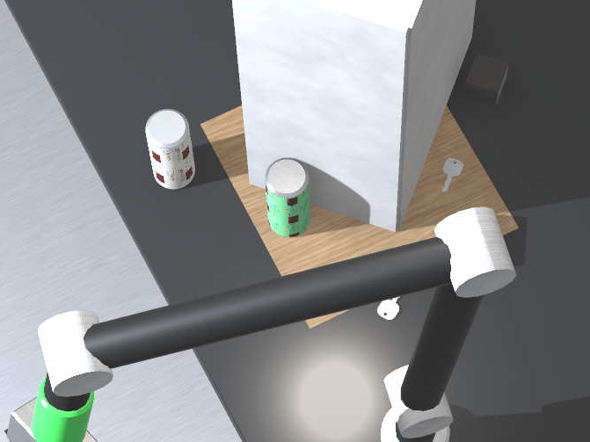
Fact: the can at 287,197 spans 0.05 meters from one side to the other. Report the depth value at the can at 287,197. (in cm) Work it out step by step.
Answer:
Actual size ≈ 5.0 cm (your figure)
Opposite edges: (266, 199), (308, 195)
Size in pixels = √((308 - 266)² + (199 - 195)²) = 42 px
Focal length ≈ 2260 px
Depth = focal length × actual size / size in pixels = 2260 × 5.0 / 42 = 269.0 cm
